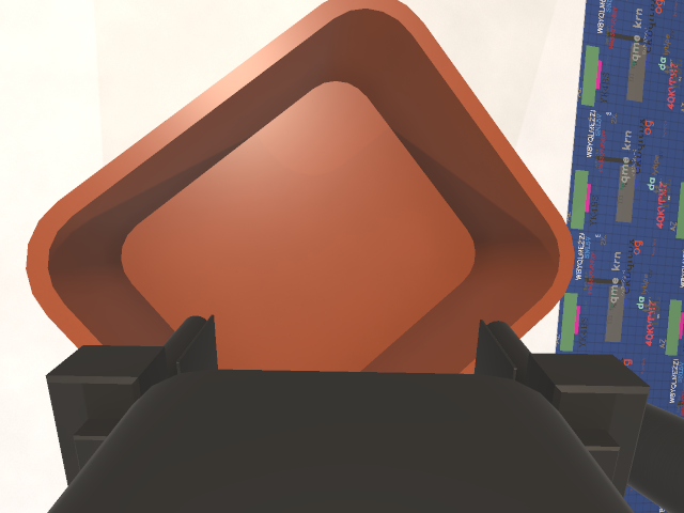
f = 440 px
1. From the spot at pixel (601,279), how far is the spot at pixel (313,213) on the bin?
112.6 cm
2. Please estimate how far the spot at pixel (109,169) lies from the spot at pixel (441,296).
20.5 cm
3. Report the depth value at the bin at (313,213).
27.3 cm
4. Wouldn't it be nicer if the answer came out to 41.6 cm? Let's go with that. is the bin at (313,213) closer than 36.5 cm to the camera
Yes
